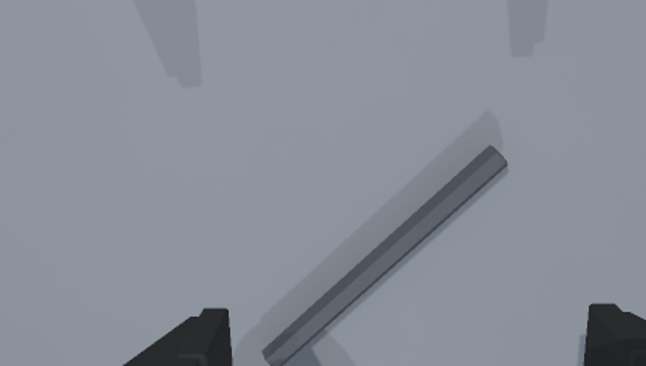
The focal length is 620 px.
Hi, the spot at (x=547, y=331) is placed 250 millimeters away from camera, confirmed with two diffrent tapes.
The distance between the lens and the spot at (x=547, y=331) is 250 millimeters.
